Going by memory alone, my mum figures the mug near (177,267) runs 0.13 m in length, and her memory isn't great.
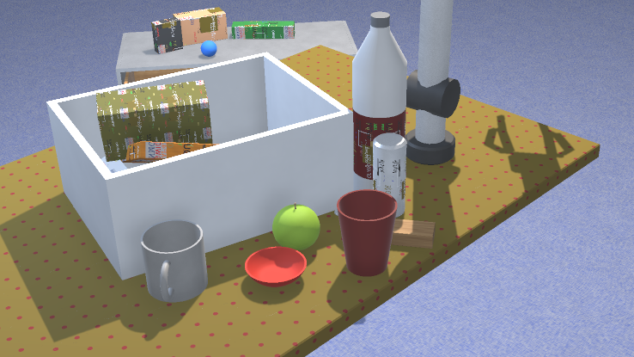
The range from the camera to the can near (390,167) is 1.39 m.
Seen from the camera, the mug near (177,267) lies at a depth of 1.23 m.
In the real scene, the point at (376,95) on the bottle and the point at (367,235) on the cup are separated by 0.25 m, point to point.
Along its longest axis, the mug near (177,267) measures 0.12 m.
